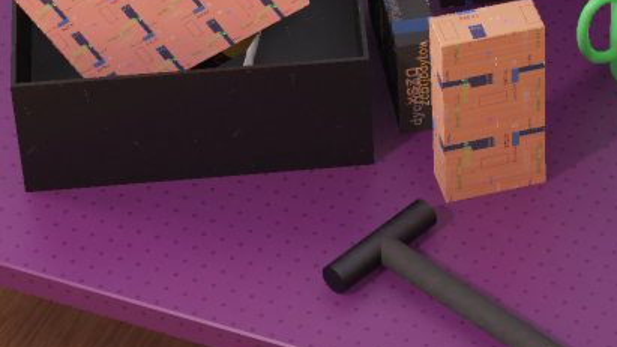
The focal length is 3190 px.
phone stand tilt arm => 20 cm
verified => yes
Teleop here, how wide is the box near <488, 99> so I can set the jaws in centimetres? 9 cm.
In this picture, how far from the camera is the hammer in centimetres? 259 cm.
